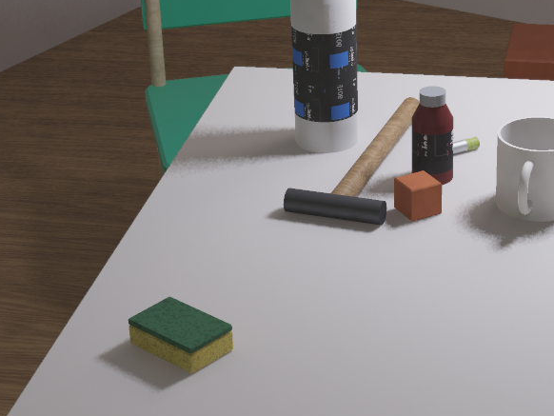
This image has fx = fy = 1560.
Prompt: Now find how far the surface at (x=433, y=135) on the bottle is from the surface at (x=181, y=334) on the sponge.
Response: 1.4 ft

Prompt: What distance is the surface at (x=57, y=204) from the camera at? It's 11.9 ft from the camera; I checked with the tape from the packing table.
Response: 11.9 ft

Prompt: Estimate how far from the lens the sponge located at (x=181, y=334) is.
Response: 4.7 ft

